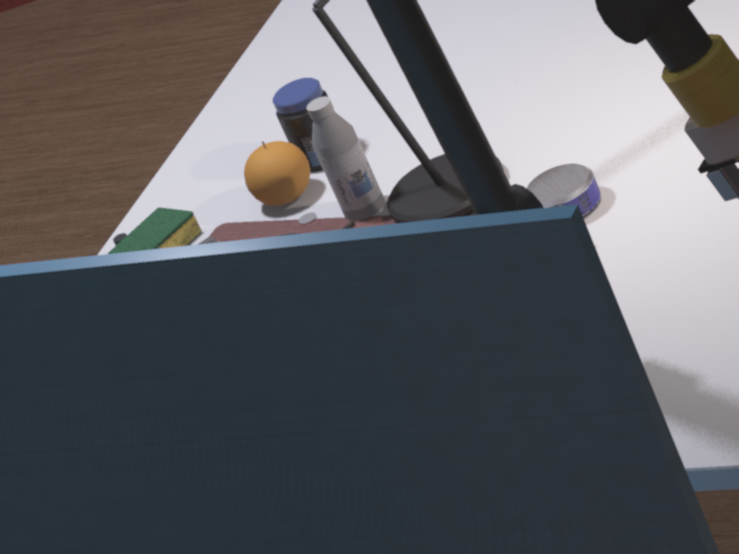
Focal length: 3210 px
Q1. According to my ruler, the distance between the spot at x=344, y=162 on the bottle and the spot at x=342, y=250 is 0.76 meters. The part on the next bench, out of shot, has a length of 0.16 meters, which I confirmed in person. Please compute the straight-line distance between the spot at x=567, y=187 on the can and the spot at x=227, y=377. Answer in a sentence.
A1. The segment joining the spot at x=567, y=187 on the can and the spot at x=227, y=377 has a length of 0.6 meters.

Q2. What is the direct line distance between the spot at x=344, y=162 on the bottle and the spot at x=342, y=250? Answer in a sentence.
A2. Taking depth into account, the spot at x=344, y=162 on the bottle and the spot at x=342, y=250 are 0.76 meters apart.

